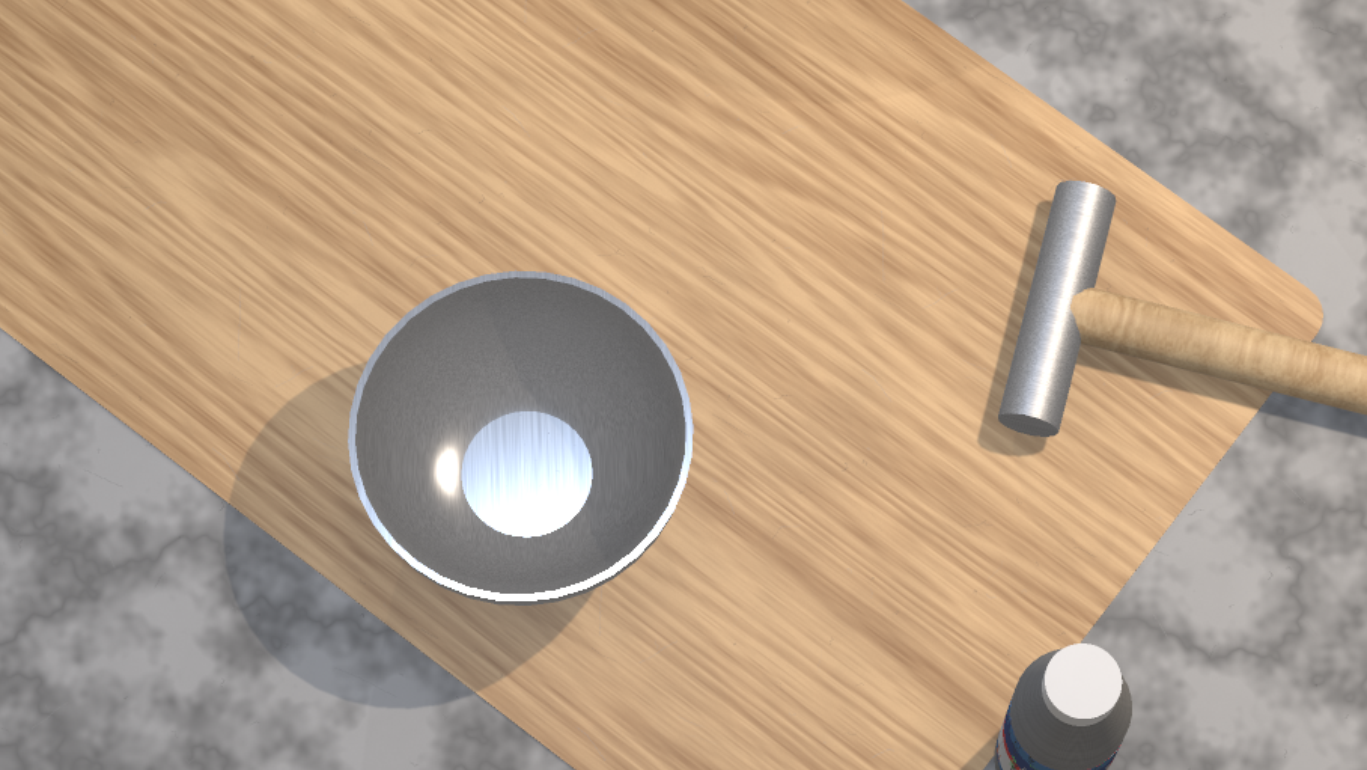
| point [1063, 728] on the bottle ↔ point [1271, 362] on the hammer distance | 0.23 m |
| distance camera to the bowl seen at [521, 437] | 1.64 m |
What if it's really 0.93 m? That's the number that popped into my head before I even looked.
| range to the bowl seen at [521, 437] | 1.64 m |
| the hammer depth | 1.63 m |
